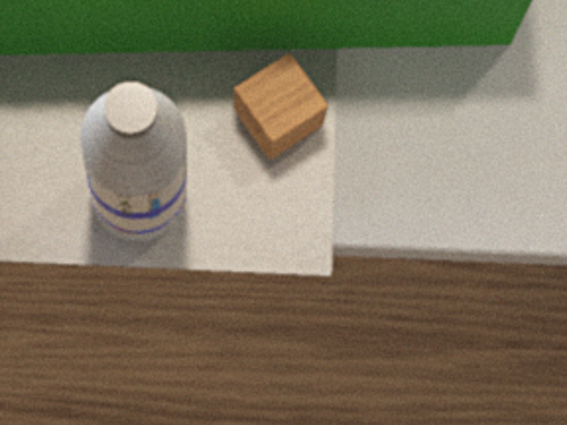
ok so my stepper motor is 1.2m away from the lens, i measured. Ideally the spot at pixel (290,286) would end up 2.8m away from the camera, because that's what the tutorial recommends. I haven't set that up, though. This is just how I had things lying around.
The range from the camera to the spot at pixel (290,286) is 2.09m.
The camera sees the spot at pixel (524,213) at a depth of 1.27m.
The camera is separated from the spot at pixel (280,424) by 2.05m.
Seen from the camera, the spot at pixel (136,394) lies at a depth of 2.05m.
